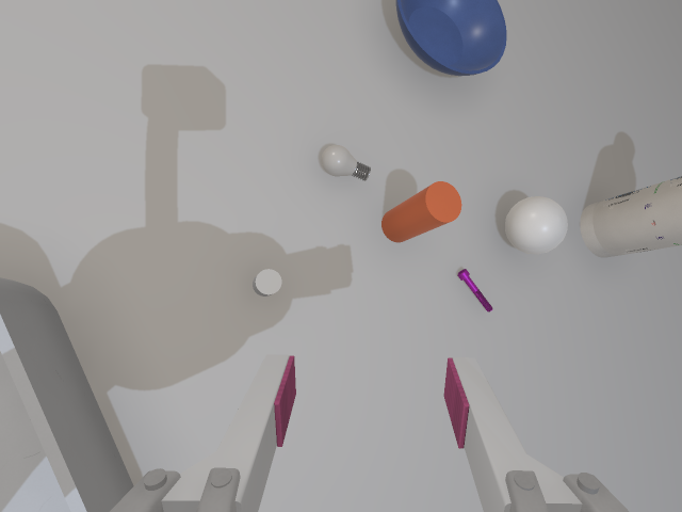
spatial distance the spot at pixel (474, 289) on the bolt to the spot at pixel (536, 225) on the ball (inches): 2.9
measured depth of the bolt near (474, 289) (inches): 12.5
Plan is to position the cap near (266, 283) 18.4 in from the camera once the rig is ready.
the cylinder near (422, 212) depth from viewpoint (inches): 9.8
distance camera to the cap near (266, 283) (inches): 10
